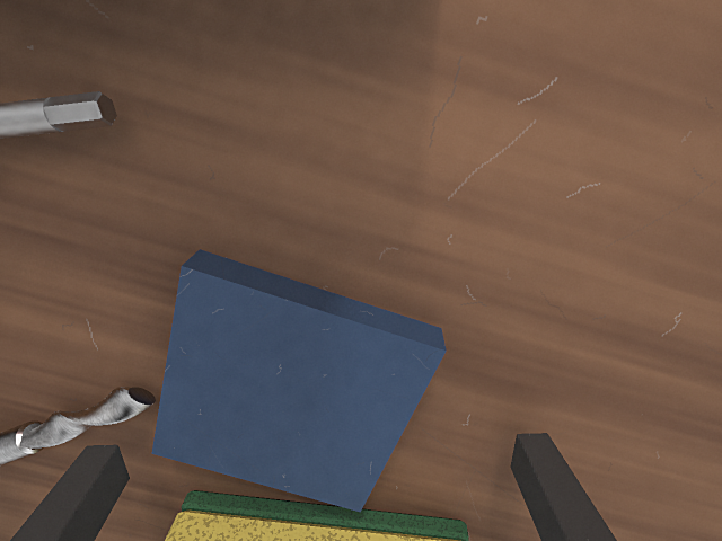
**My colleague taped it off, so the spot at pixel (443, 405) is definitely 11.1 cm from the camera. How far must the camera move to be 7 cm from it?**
4.1 cm

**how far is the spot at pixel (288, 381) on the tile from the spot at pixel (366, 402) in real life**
2 cm

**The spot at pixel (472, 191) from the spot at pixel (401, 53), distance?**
3 cm

